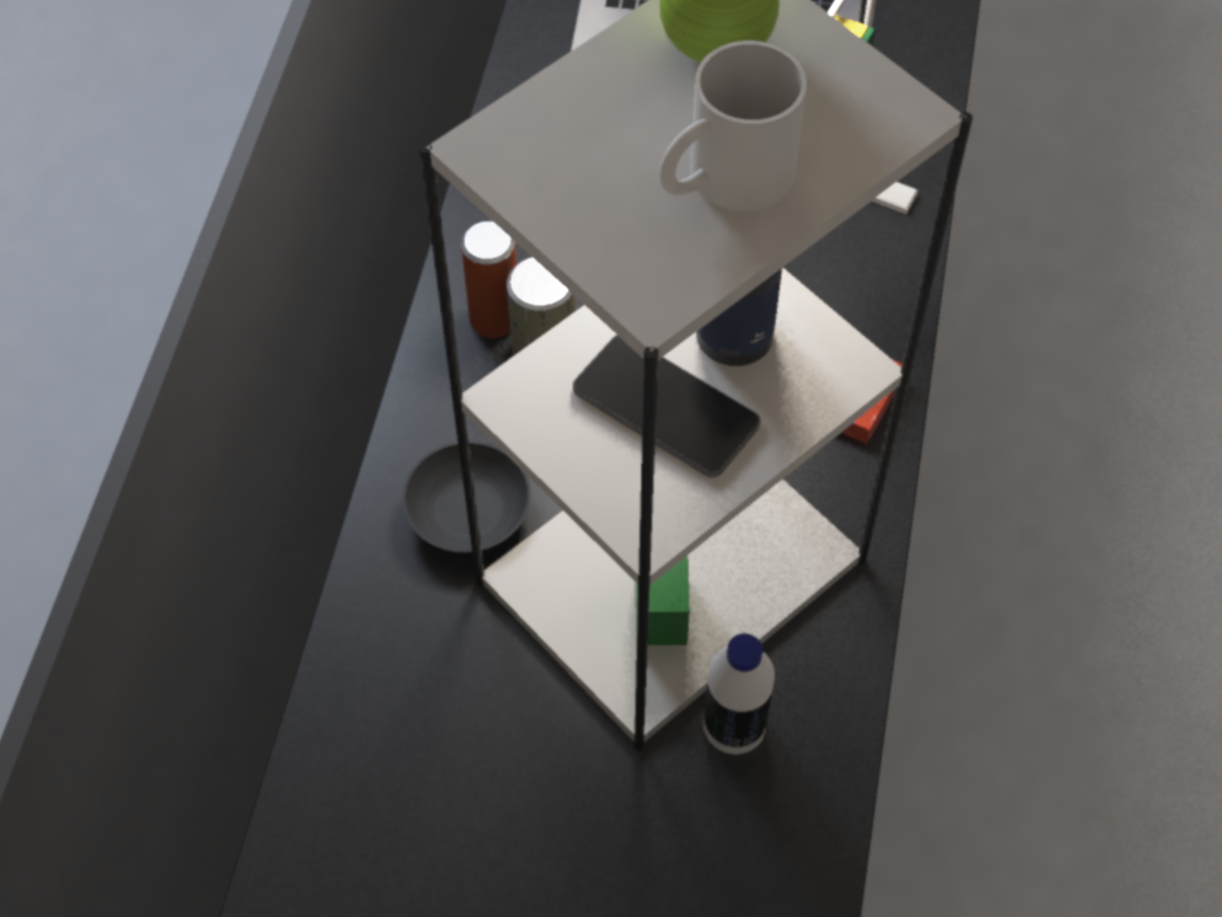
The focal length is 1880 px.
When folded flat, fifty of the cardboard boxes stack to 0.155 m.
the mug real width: 0.069 m
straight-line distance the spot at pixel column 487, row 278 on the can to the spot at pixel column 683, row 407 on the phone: 0.413 m
